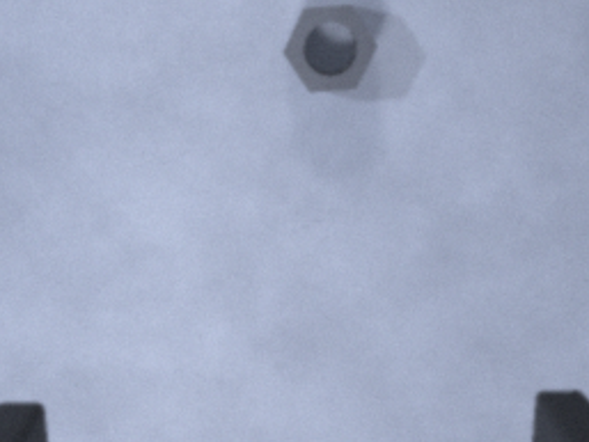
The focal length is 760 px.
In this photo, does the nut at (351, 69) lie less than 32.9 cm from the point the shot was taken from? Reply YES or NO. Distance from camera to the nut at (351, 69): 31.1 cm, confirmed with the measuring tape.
YES

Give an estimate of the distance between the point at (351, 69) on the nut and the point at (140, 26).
9.3 cm

